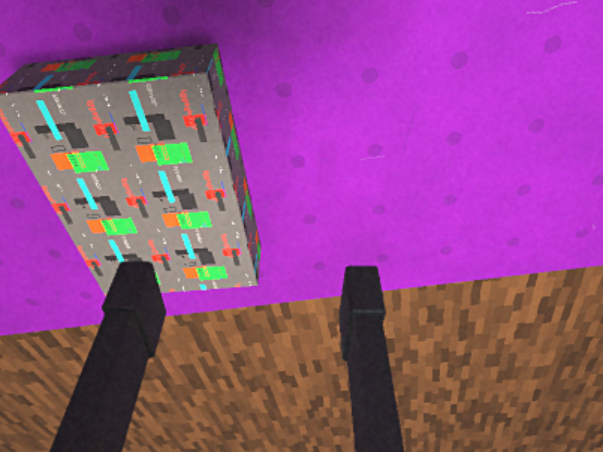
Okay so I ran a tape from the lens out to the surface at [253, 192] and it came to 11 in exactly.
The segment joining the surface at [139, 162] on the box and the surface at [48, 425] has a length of 69 in.
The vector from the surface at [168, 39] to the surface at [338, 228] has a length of 6 in.
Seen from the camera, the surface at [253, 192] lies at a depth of 11 in.
